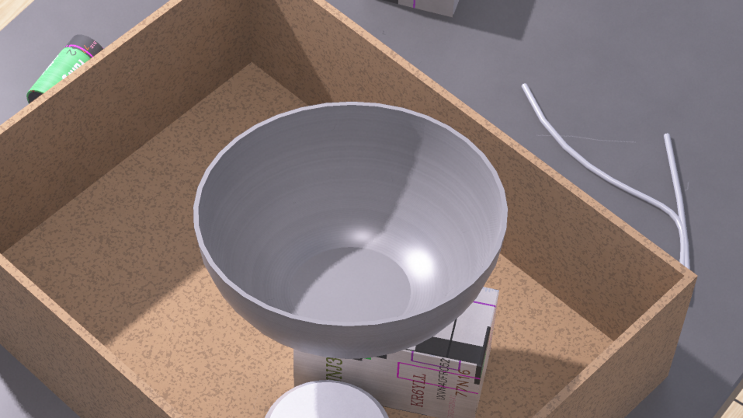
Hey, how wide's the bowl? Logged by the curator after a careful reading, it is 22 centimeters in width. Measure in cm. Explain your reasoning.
Physical span ≈ 22.0 cm (from the question)
So the width is 22.0 cm.
